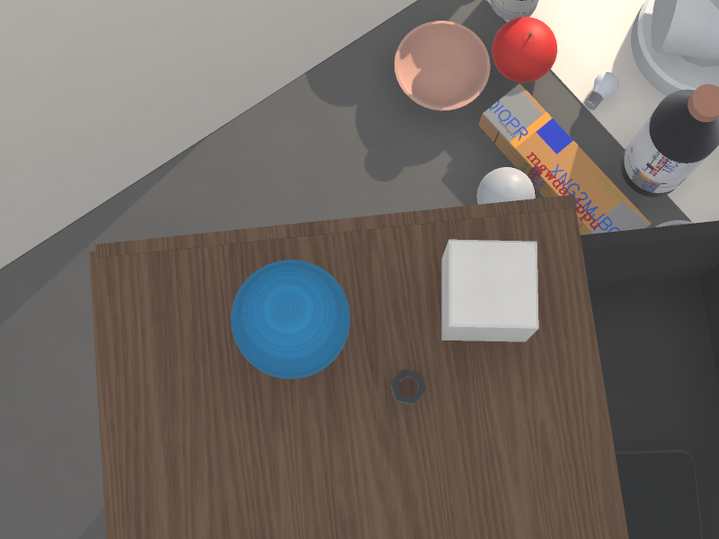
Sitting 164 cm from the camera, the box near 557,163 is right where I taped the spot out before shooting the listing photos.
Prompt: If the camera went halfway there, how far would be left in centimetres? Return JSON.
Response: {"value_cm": 82}

